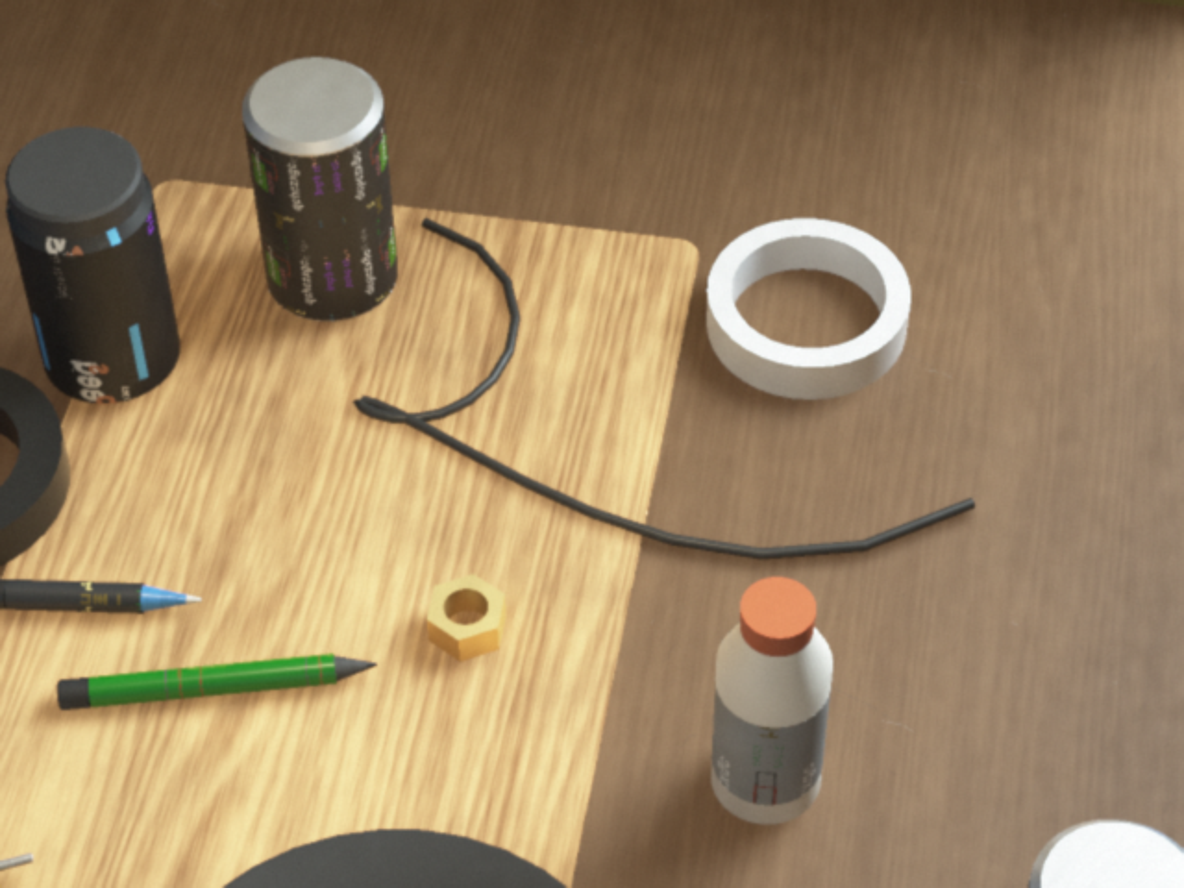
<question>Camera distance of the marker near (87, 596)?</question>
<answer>4 feet</answer>
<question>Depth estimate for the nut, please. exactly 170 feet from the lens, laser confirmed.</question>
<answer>That 170 feet doesn't fit this picture. I'd estimate 4 feet.</answer>
